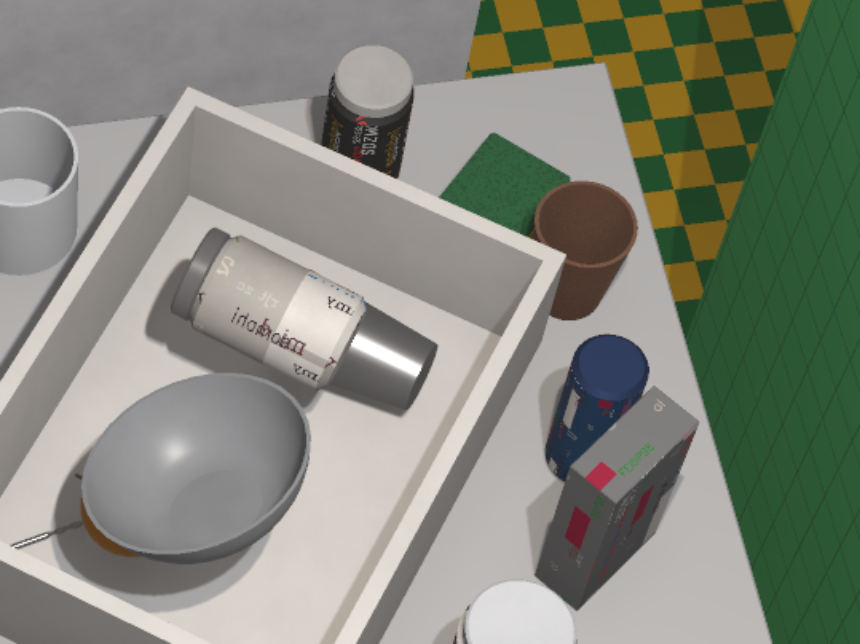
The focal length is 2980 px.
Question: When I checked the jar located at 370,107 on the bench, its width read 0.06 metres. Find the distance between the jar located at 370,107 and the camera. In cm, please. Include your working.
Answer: True size = 6.0 cm, as given
Opposite edges: (328, 100), (408, 115)
Size in the image = √((408 - 328)² + (115 - 100)²) = 81 px
Distance = focal length · true size / size in the image = 2980 · 6.0 / 81 = 220.7 cm
